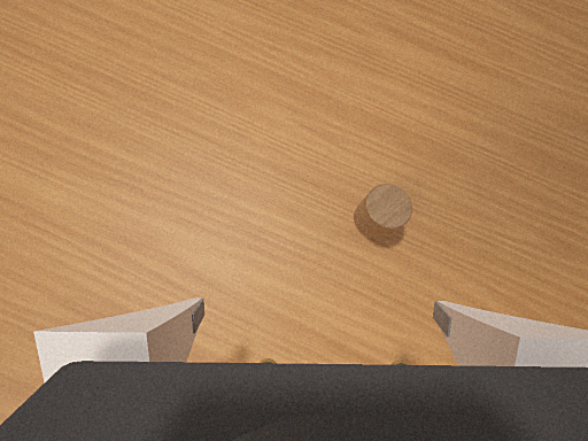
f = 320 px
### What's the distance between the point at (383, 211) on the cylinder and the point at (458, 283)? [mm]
90 mm

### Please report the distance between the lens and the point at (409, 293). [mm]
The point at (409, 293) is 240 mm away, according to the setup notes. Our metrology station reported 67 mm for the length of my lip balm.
240 mm

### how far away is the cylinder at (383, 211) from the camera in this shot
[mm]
222 mm

